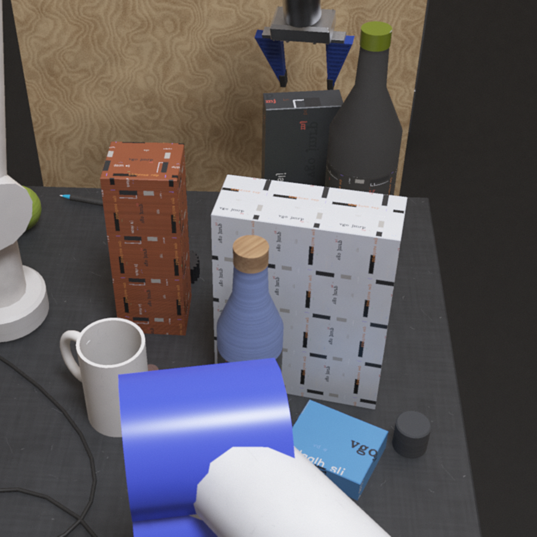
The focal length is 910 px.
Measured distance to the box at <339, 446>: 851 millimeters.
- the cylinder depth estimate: 849 millimeters
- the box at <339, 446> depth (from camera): 851 millimeters
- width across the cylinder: 32 millimeters
